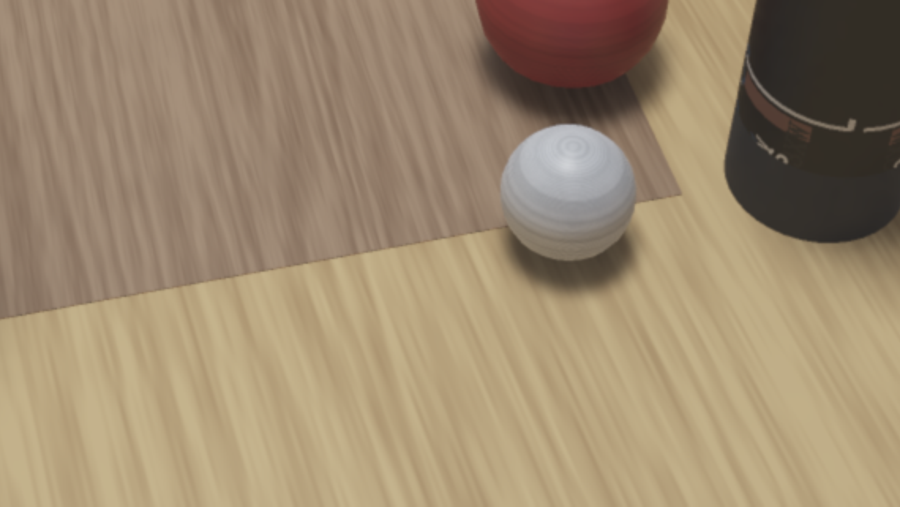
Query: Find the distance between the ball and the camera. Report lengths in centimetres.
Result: I'd say 73.2 cm.
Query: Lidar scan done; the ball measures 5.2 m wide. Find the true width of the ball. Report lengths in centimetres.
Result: It looks closer to 5.2 cm, so I'd double-check that 5.2 m.
